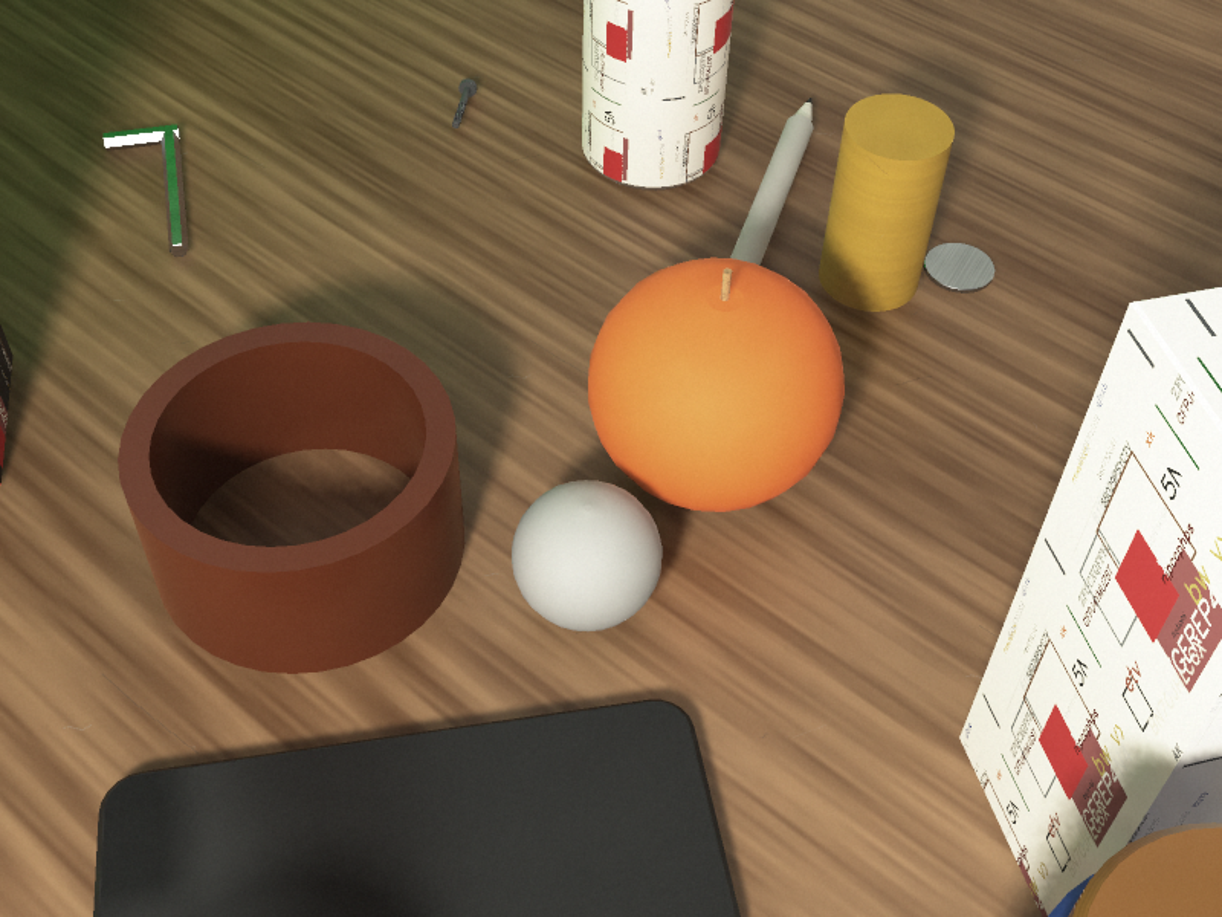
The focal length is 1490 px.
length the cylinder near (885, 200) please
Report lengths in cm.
About 7.3 cm
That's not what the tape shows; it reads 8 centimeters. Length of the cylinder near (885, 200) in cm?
8 cm
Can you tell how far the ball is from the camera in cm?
About 43.7 cm
